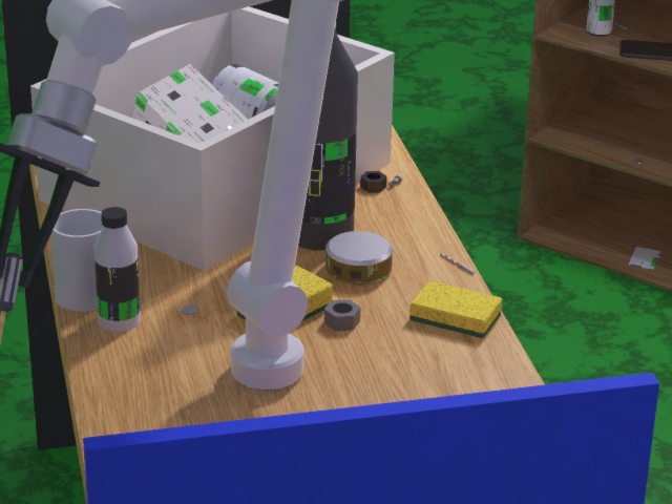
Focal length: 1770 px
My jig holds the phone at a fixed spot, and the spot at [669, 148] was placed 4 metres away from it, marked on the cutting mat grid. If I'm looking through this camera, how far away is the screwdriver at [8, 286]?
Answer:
1.91 metres
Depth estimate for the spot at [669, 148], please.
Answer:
4 metres
